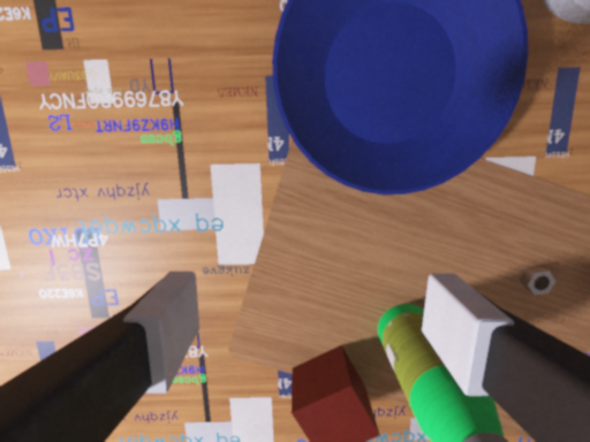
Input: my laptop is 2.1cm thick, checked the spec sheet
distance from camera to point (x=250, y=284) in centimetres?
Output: Roughly 26.4cm.
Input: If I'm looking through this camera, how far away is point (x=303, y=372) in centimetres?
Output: Roughly 26.8cm.
